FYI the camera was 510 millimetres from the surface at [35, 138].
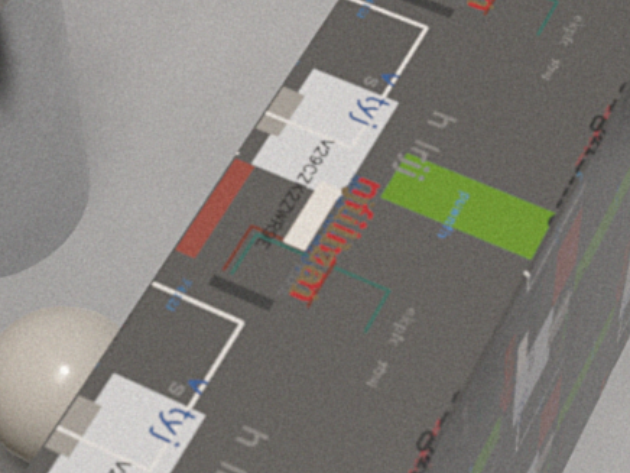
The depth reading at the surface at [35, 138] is 510 millimetres.
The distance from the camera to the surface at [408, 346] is 316 millimetres.
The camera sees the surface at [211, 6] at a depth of 623 millimetres.
